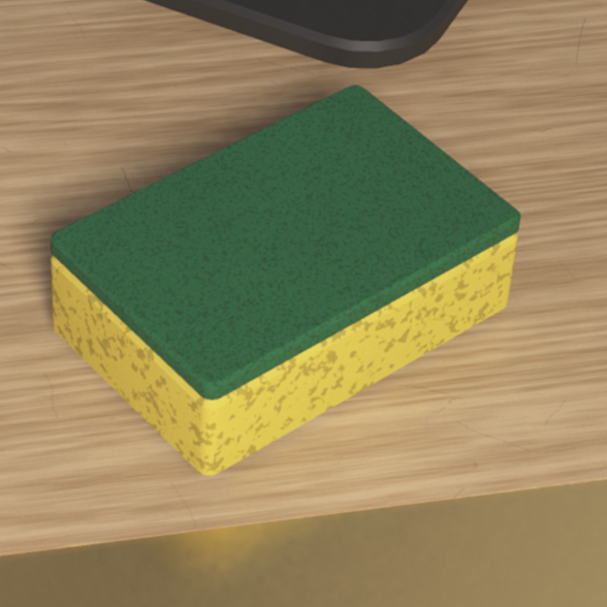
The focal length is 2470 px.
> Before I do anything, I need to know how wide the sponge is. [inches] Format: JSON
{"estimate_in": 2.8}
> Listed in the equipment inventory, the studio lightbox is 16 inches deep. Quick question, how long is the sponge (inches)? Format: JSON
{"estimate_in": 4.2}
